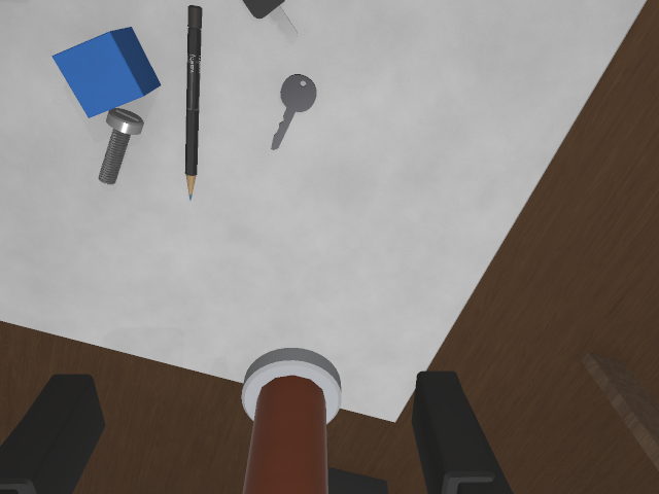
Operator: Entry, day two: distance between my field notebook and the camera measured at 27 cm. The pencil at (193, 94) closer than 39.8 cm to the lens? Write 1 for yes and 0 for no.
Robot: 1
